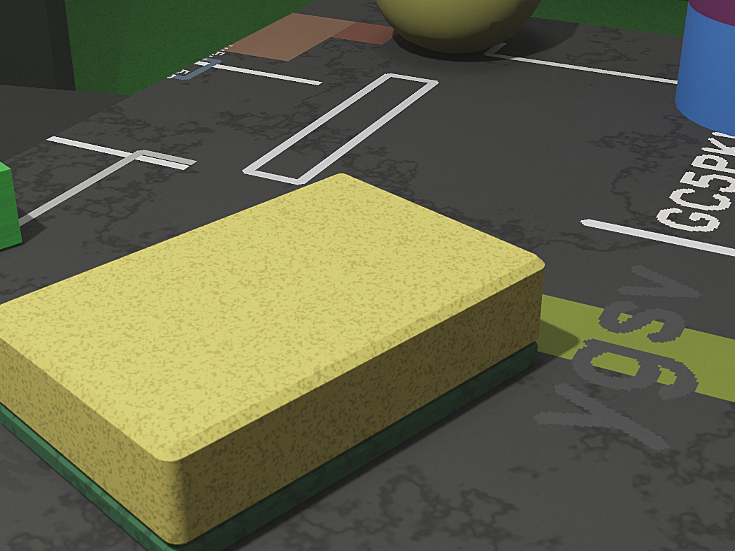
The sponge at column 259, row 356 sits 24.6 centimeters from the camera.
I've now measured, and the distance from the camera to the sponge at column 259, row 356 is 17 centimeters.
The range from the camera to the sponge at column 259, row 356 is 17 centimeters.
